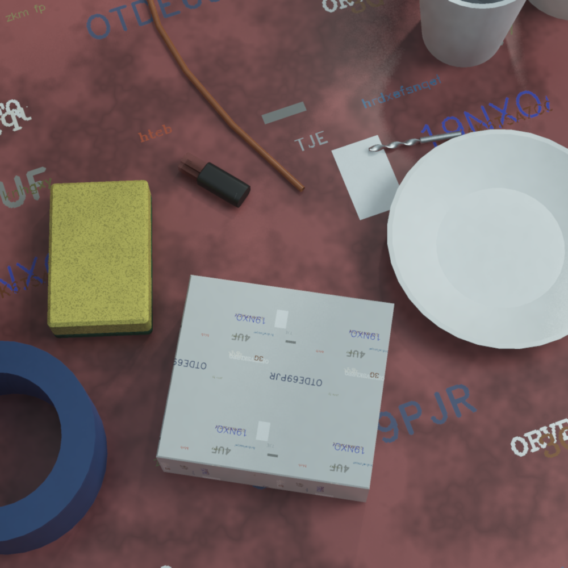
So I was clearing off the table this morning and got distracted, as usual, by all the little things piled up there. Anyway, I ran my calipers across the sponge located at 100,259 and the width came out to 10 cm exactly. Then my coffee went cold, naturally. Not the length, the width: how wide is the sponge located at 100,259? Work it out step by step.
True size = 10.0 cm (as stated)
So the width is 10.0 cm.
